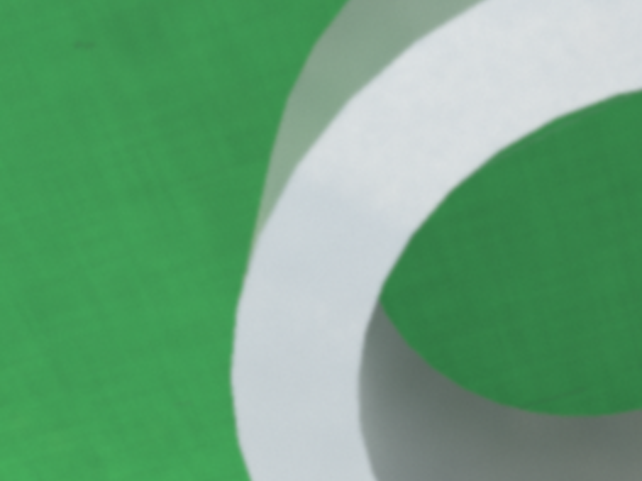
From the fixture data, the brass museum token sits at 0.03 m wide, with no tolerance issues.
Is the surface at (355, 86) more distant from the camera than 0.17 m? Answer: no
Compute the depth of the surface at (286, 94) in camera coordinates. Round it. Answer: 0.16 m
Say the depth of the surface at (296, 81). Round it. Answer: 0.15 m
